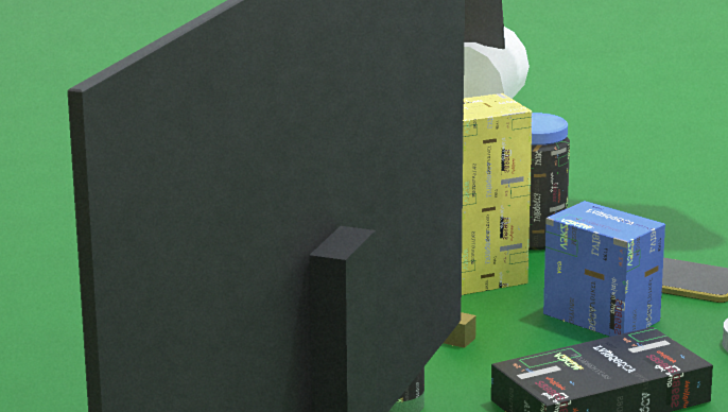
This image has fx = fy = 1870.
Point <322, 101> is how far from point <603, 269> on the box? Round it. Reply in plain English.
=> About 61 cm.
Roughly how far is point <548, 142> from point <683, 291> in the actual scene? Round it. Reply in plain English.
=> It comes to 21 cm.
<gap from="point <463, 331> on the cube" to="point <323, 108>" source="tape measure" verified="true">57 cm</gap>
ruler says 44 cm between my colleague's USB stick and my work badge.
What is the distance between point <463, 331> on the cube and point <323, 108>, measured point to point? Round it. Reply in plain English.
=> 57 cm, going by the figure you gave.
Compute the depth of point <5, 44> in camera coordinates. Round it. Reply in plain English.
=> The camera is 272 cm from point <5, 44>.
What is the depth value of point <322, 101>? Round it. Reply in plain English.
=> The camera is 119 cm from point <322, 101>.
